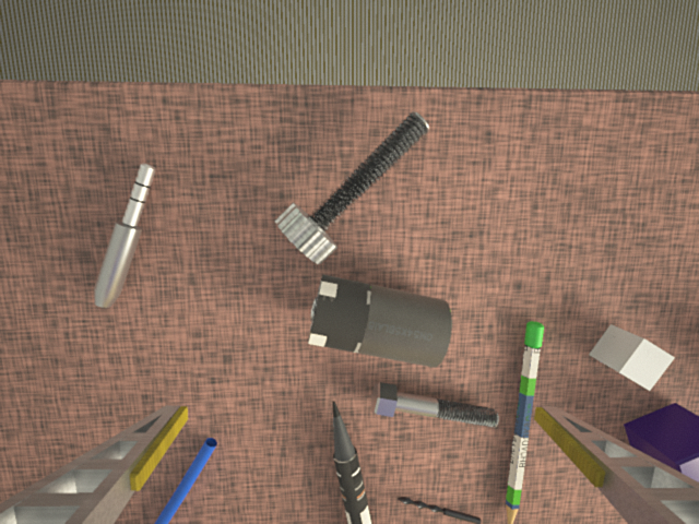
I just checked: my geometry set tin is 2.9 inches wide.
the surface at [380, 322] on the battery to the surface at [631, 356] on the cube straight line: 5.1 inches
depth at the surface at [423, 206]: 6.8 inches
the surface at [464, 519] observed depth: 7.9 inches
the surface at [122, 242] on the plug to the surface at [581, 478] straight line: 11.2 inches
